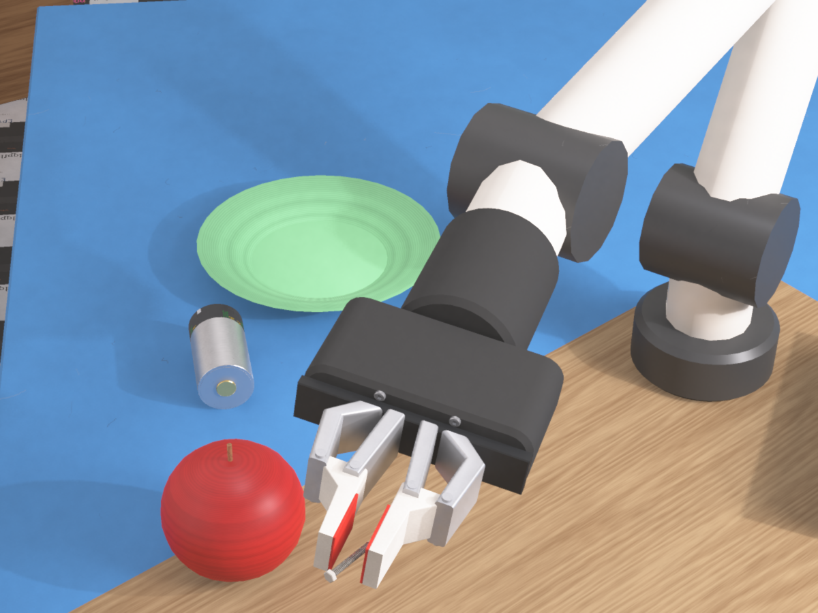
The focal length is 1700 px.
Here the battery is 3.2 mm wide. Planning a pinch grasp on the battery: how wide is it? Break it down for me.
3.2 mm can't be right, so I'll go by the picture.
Distance ≈ 99.0 cm
Edge pixels: (194, 361), (247, 351)
Apparent span = √((247 − 194)² + (361 − 351)²) = 54 px
Real span = distance × apparent span / focal length = 99.0 × 54 / 1700 = 3.1 cm
